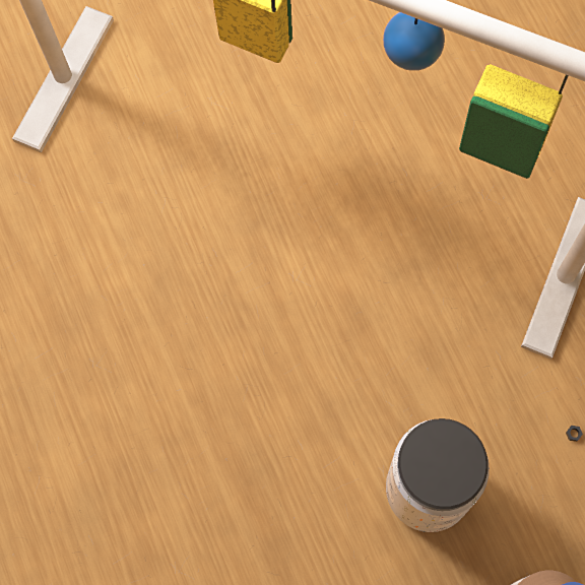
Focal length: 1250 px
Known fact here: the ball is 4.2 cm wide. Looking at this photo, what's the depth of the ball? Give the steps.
Physical size ≈ 4.2 cm (from the question)
Opposite edges: (384, 34), (440, 55)
Size in pixels = √((440 − 384)² + (55 − 34)²) = 60 px
Distance = focal length × physical size ÷ size in pixels = 1250 × 4.2 ÷ 60 = 87.5 cm
